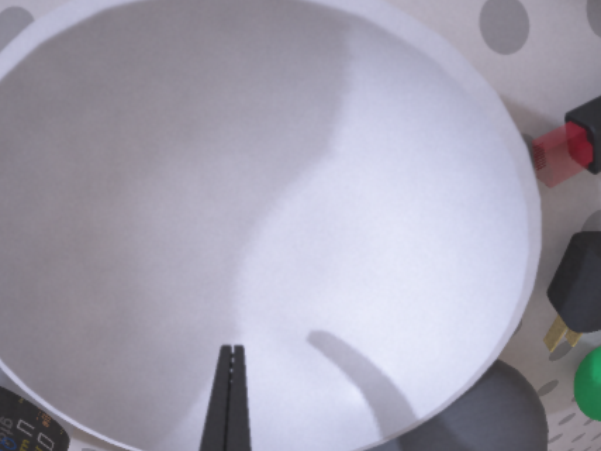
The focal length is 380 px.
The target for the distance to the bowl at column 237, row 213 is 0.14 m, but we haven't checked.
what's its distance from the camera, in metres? 0.089
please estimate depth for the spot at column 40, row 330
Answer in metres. 0.08
